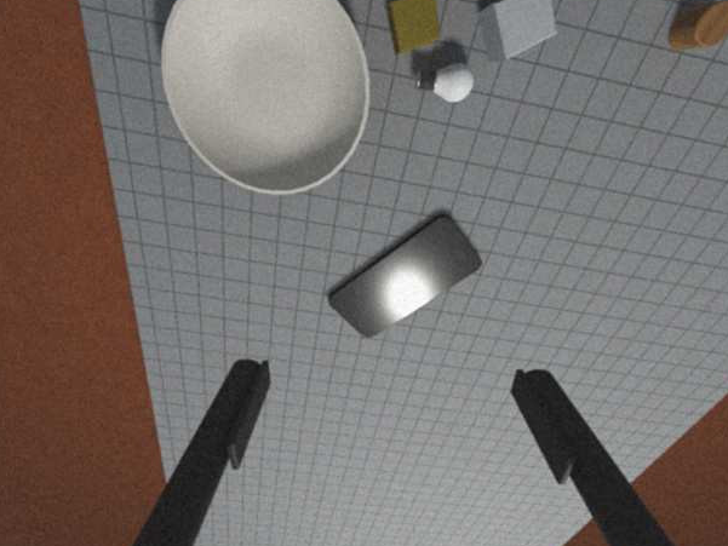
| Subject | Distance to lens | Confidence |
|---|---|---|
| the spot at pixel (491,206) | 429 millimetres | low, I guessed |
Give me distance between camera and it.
Around 318 millimetres.
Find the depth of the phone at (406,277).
Around 345 millimetres.
